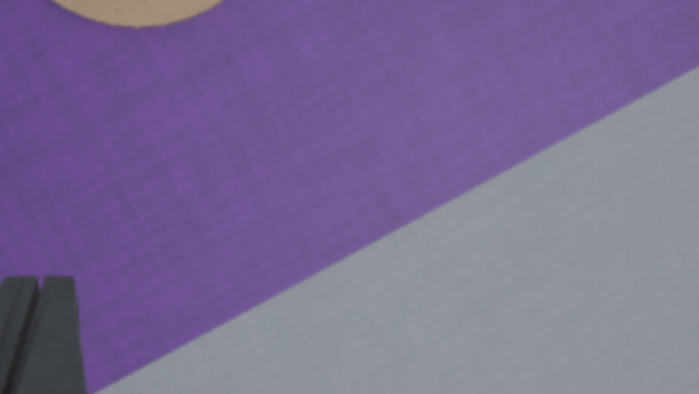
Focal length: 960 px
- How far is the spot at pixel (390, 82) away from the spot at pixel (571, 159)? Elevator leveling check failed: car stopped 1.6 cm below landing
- Around 6.4 cm, point to point.
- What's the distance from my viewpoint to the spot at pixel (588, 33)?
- The camera is 31.4 cm from the spot at pixel (588, 33).
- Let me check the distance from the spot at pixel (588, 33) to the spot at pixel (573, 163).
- I get 4.2 cm.
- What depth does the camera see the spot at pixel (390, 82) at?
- It's about 30.5 cm away.
